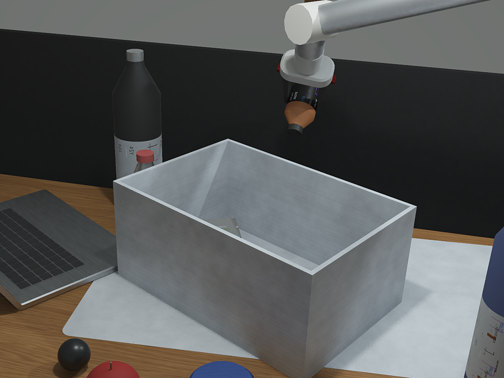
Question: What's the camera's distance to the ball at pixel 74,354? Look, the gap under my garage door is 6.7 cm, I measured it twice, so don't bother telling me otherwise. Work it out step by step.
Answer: Physical size ≈ 4.2 cm
Endpoints: (57, 354), (90, 354)
Size in the image = 90 - 57 = 33 px
Focal length ≈ 670 px
Distance = focal length * physical size / size in the image = 670 * 4.2 / 33 = 85.3 cm
